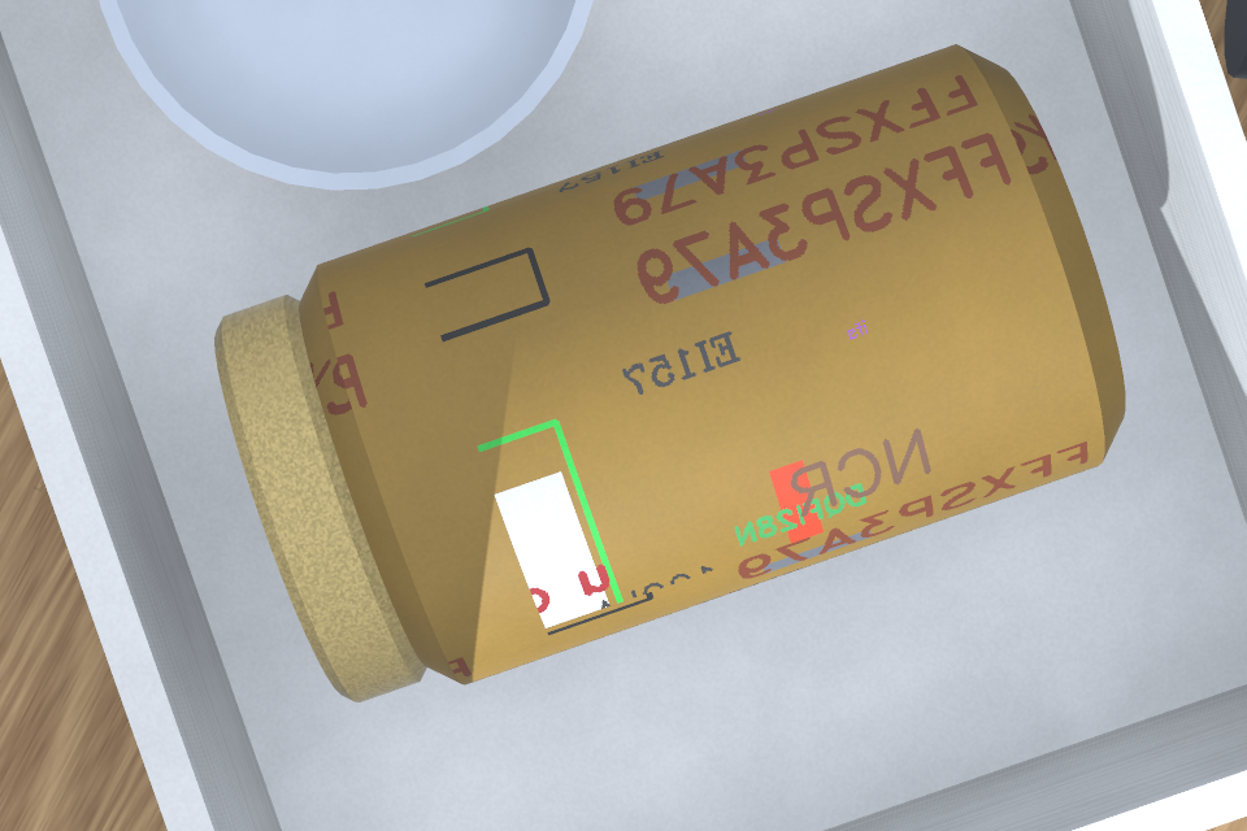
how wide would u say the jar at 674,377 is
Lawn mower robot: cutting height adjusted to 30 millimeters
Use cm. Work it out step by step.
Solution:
Depth ≈ 53.6 cm
Edges: (600, 166), (745, 587)
Apparent size = √((745 − 600)² + (587 − 166)²) = 445 px
Focal length ≈ 3200 px
Physical size = depth × apparent size ÷ focal length = 53.6 × 445 ÷ 3200 = 7.5 cm
